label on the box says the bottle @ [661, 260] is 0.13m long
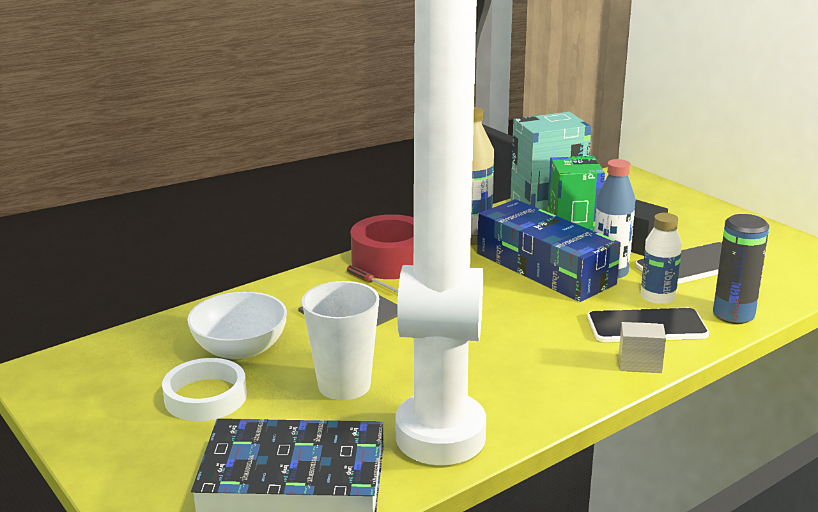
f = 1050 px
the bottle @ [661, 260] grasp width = 0.05m
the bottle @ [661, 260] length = 0.13m
